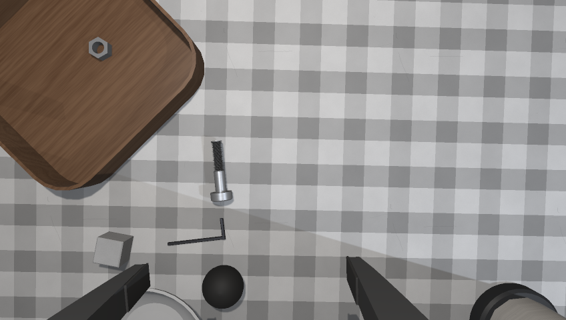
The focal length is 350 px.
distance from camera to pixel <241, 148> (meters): 0.38
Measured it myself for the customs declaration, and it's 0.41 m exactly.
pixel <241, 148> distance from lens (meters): 0.41
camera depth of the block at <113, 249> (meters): 0.38
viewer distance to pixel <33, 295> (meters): 0.41
